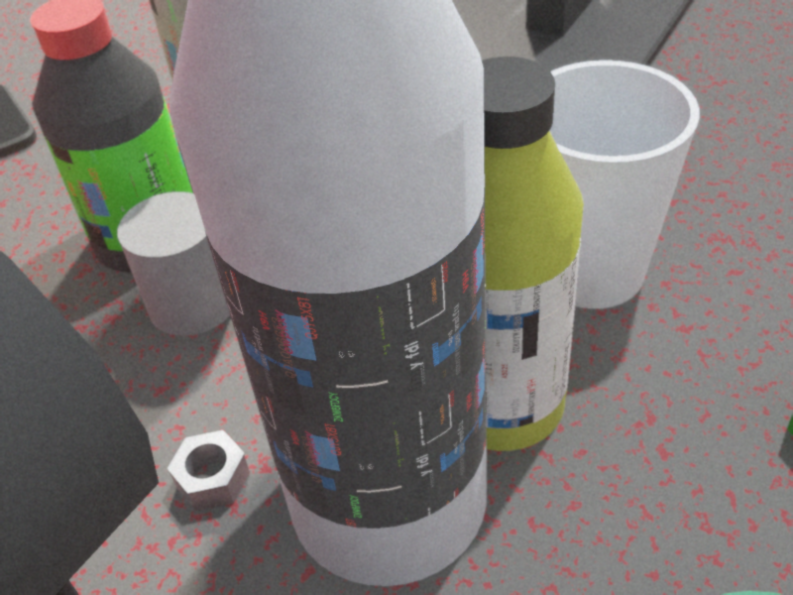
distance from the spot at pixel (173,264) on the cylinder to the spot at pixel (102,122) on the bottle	6.8 centimetres
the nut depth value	36.6 centimetres
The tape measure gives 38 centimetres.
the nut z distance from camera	38 centimetres
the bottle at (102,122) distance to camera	40.7 centimetres
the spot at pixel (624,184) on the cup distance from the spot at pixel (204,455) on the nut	20.4 centimetres
